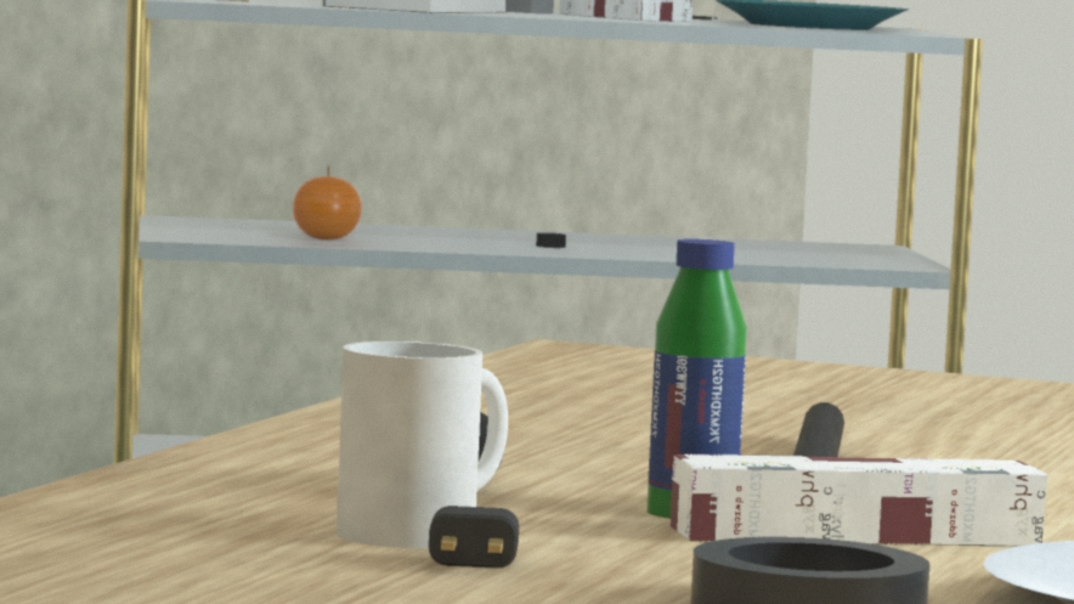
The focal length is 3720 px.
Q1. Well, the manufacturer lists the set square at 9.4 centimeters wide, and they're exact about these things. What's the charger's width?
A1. about 3 centimeters

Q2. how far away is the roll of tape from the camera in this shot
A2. about 164 centimeters

